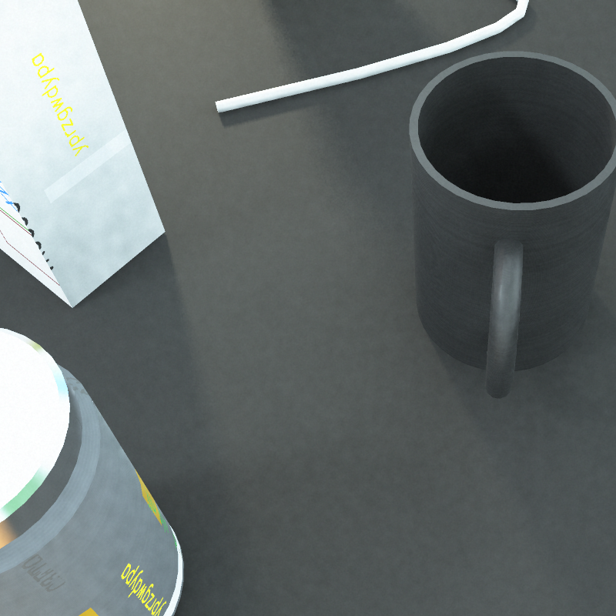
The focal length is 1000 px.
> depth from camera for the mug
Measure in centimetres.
41.1
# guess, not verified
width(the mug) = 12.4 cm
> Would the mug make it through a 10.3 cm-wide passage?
yes
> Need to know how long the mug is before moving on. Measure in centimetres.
12.8
